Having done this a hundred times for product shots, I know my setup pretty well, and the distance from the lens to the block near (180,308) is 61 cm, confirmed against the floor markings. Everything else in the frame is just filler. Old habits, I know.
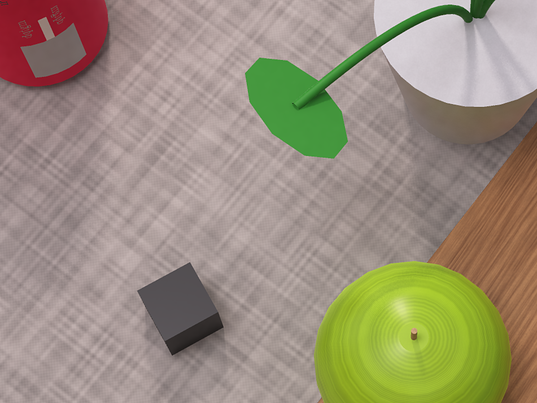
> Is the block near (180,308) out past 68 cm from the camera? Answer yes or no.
no
